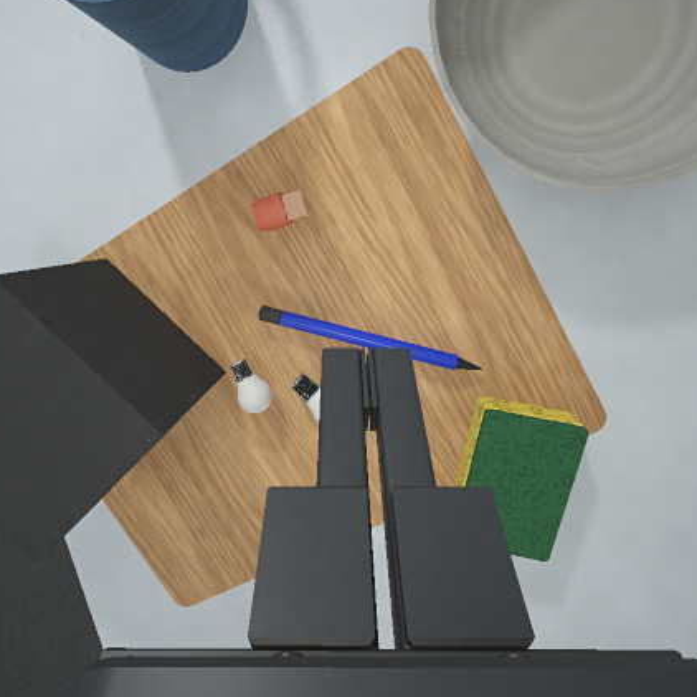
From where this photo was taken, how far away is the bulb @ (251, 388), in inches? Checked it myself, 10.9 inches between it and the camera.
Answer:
10.9 inches
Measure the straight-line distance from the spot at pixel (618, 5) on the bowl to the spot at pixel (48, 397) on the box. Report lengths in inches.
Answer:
13.8 inches
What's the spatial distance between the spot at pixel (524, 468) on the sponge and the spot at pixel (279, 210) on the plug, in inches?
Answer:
8.3 inches
